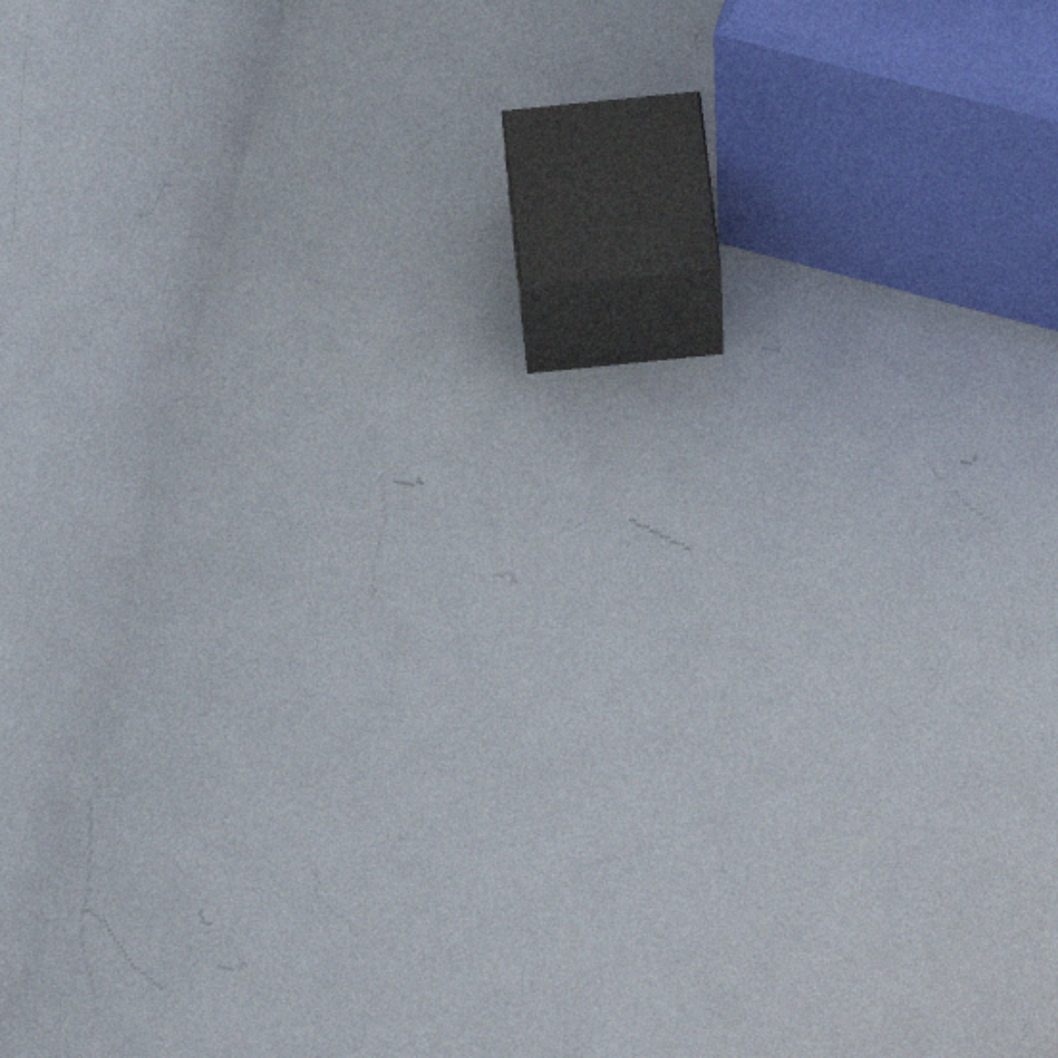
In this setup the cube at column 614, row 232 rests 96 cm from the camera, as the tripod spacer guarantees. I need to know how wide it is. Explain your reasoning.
Depth = 96.0 cm (your figure)
Opposite edges: (514, 242), (713, 222)
Apparent span = sqrt((713 - 514)^2 + (242 - 222)^2) = 200 px
Focal length: about 7120 px
Real span = depth * apparent span / focal length = 96.0 * 200 / 7120 = 2.7 cm
